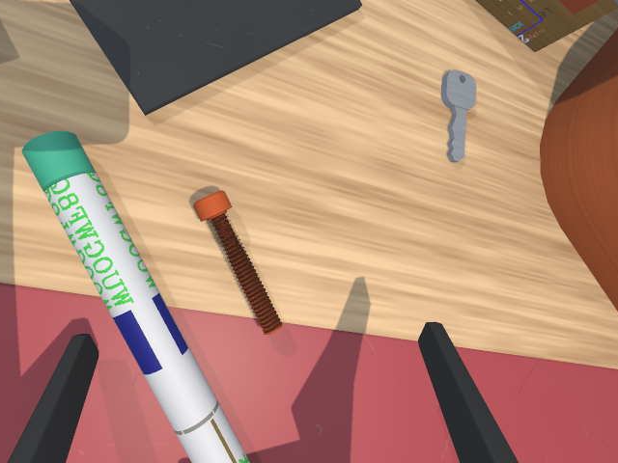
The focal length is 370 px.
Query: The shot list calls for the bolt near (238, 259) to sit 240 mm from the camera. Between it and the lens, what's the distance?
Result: 130 mm
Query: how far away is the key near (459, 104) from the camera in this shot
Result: 186 mm
